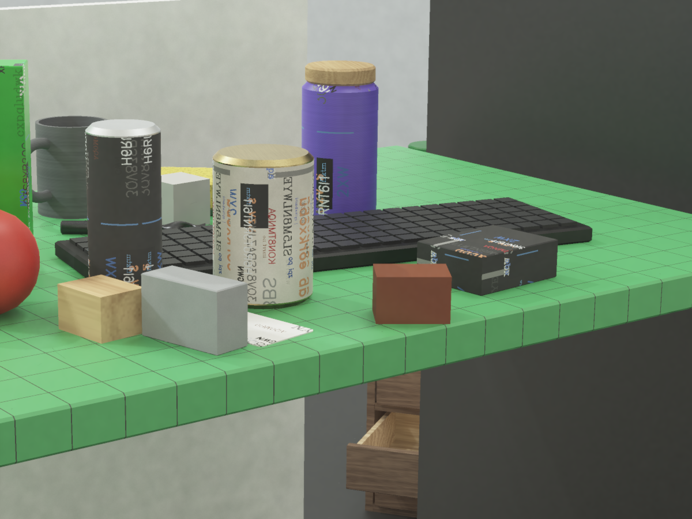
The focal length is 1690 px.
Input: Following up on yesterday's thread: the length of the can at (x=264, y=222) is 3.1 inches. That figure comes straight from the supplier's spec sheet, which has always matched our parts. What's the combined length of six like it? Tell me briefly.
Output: It works out to 18.6 inches.
